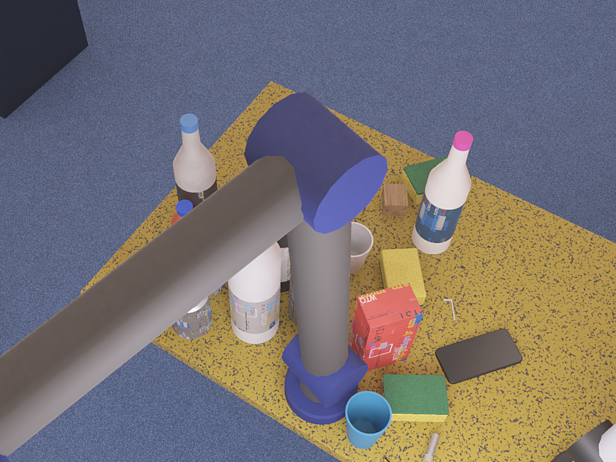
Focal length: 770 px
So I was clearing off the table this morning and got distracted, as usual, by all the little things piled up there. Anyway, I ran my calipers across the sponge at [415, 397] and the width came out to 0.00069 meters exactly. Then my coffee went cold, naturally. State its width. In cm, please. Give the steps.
0.00069 meters can't be right, so I'll go by the picture.
Distance from the camera ~ 128.7 cm
Edge pixels: (384, 397), (447, 398)
Size in the image = sqrt((447 - 384)**2 + (398 - 397)**2) = 63 px
Physical size = distance from the camera * size in the image / focal length = 128.7 * 63 / 770 = 10.5 cm
